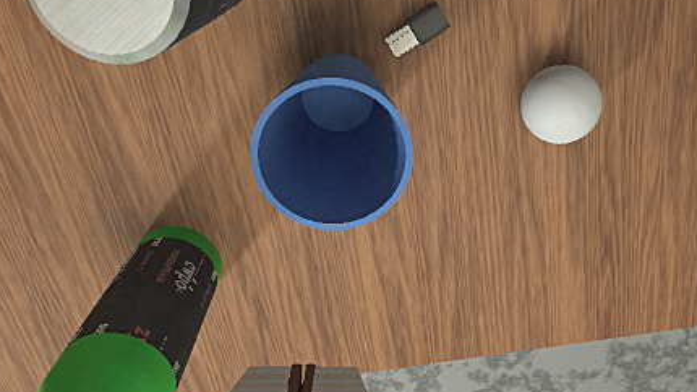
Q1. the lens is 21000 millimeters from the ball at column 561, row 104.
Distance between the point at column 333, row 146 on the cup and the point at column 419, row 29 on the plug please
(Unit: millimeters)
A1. roughly 78 millimeters

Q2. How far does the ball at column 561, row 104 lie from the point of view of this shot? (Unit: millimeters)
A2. I think there's been a mix-up: it looks like 295 millimeters, not 21000 millimeters.

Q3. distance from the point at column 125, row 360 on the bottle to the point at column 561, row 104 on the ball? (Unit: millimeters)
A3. roughly 242 millimeters

